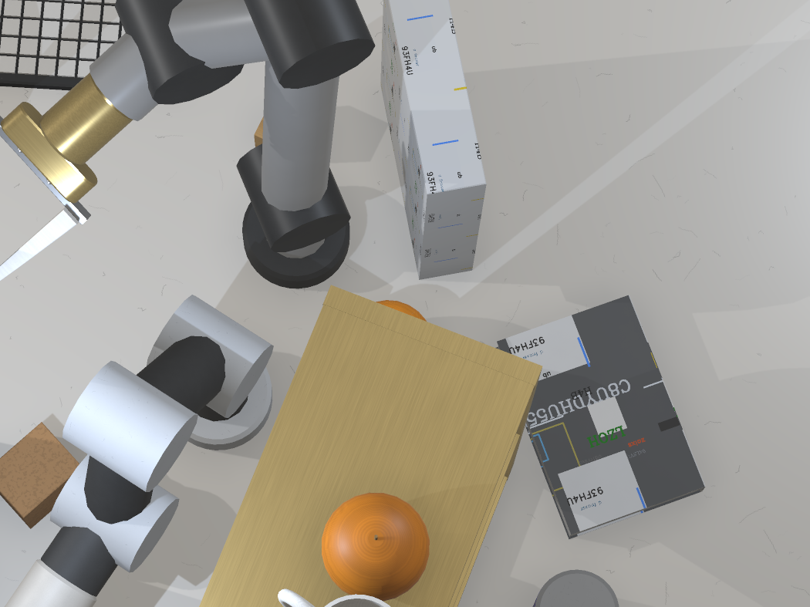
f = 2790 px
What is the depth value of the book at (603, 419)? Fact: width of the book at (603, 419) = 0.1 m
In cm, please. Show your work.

True span = 10.0 cm (given)
Endpoints: (531, 442), (667, 390)
Span in the image = √((667 − 531)² + (442 − 390)²) = 146 px
Distance = focal length × true span / span in the image = 2790 × 10.0 / 146 = 191.1 cm
